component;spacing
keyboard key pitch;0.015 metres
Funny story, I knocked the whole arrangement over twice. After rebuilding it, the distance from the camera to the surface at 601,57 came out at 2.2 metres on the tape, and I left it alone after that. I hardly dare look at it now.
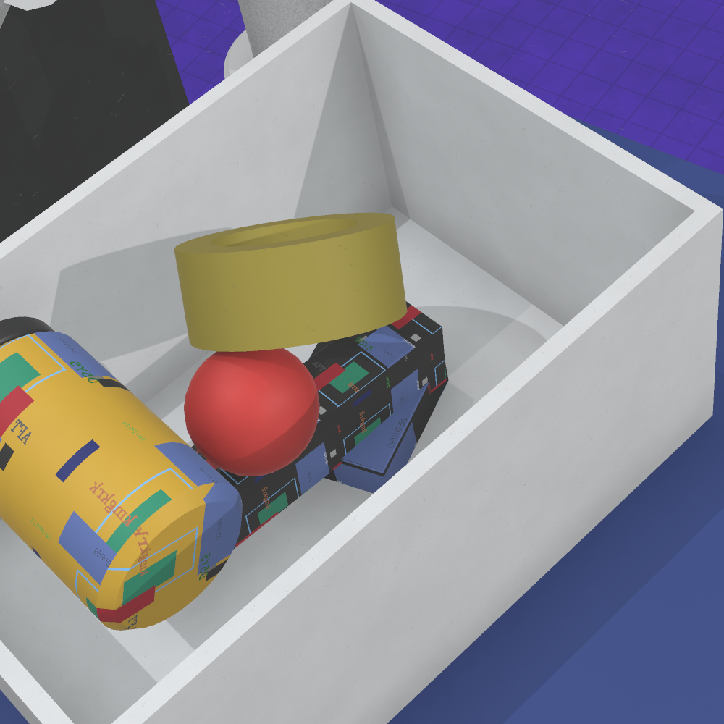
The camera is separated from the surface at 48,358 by 0.791 metres.
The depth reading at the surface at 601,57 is 2.2 metres.
